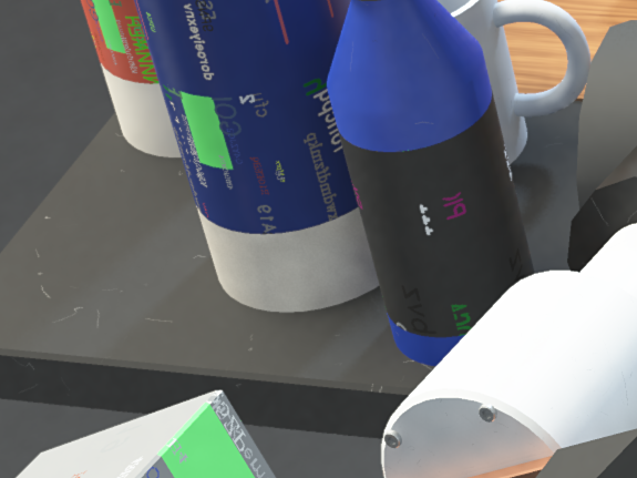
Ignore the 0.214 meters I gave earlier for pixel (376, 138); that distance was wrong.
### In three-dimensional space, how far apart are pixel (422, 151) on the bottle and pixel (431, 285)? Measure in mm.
From pixel (422, 151) on the bottle to pixel (431, 285) it is 63 millimetres.

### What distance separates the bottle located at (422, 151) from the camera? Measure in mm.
The distance from the camera to the bottle located at (422, 151) is 1189 millimetres.

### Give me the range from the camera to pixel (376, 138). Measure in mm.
Pixel (376, 138) has a depth from the camera of 1190 millimetres.

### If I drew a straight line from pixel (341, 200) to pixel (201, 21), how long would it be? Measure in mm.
Between pixel (341, 200) and pixel (201, 21), the distance is 102 millimetres.

